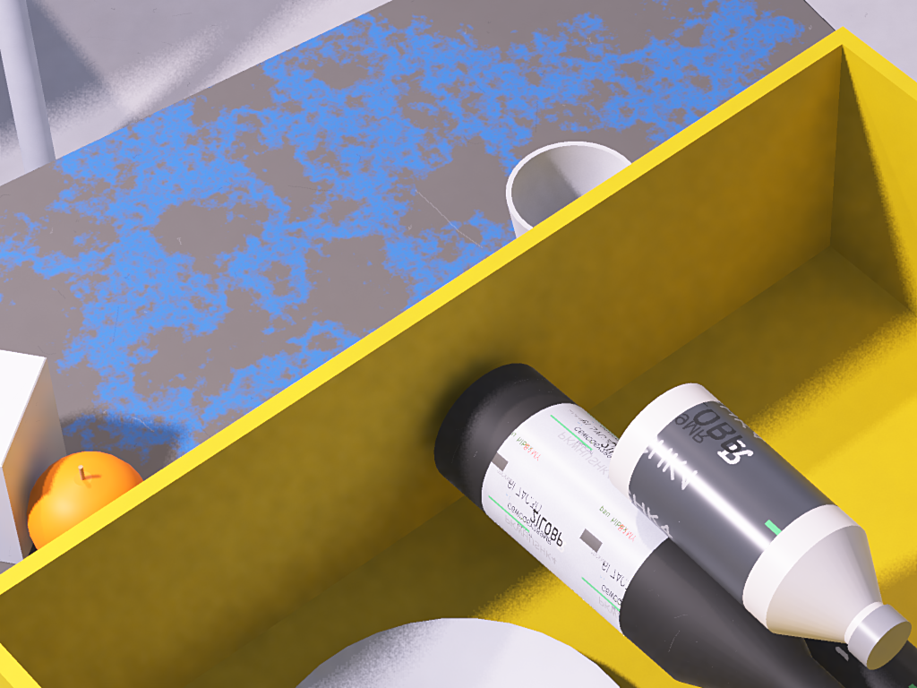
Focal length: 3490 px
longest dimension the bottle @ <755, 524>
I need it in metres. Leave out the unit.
0.17
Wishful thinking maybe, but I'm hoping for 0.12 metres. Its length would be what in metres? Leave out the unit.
0.17
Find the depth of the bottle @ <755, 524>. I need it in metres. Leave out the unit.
1.69
